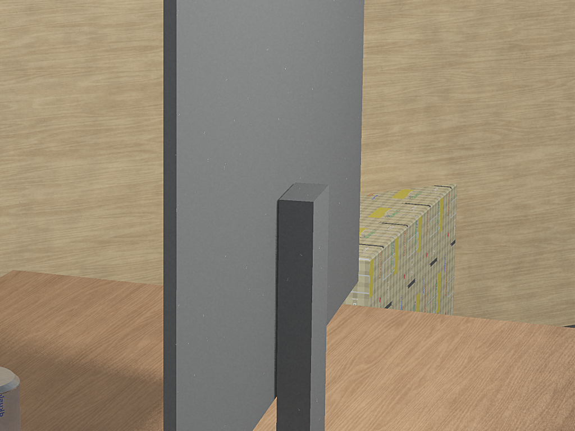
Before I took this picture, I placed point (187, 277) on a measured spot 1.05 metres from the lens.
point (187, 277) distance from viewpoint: 1.05 metres
